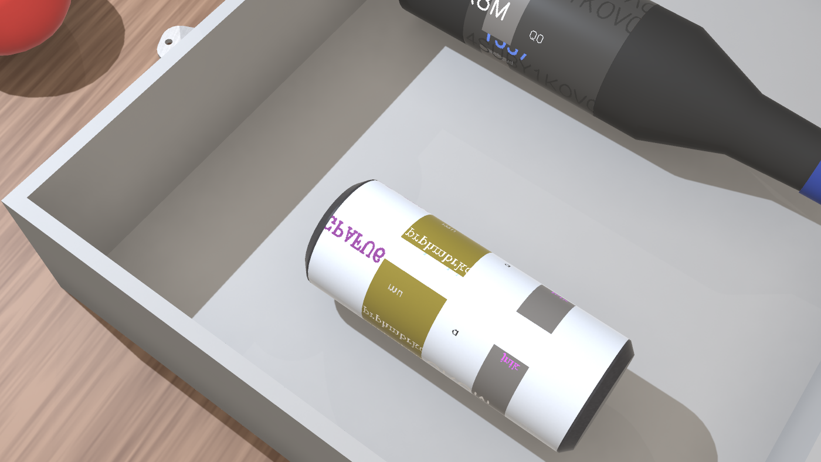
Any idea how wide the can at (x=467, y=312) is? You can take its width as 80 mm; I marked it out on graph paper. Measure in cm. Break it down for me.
True size = 8.0 cm (as stated)
There's nothing to calculate: the width is 8.0 cm.
